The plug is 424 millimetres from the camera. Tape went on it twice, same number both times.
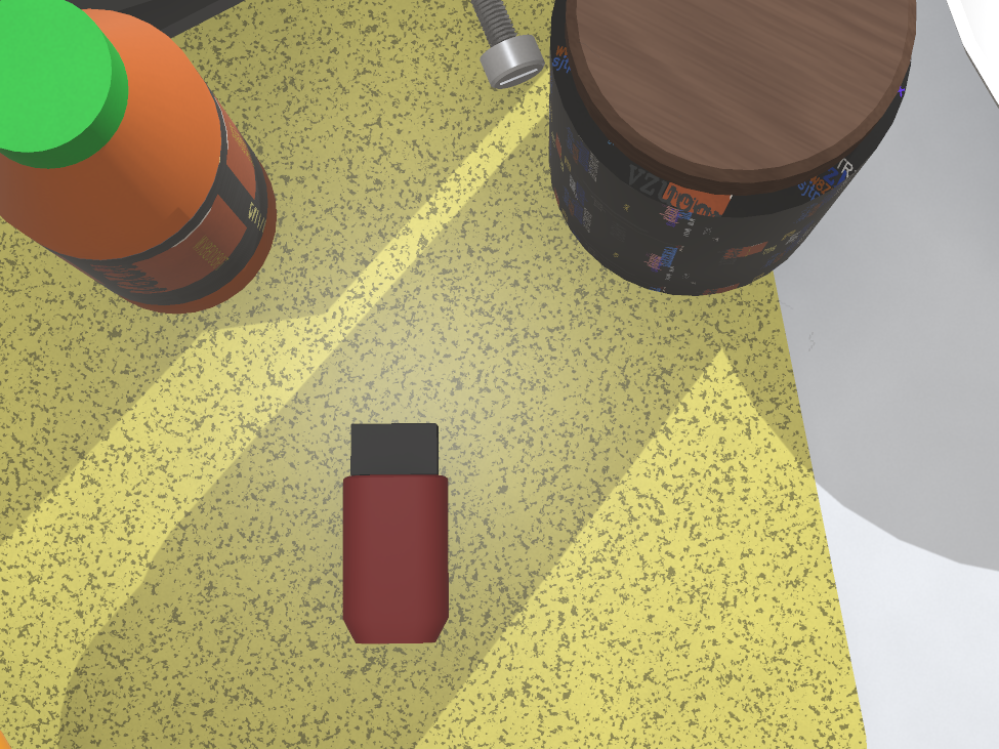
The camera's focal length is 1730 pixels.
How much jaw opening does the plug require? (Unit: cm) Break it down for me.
Distance = 42.4 cm (your figure)
Opposite edges: (343, 533), (448, 533)
Apparent size = 448 - 343 = 105 px
Real size = distance * apparent size / focal length = 42.4 * 105 / 1730 = 2.6 cm
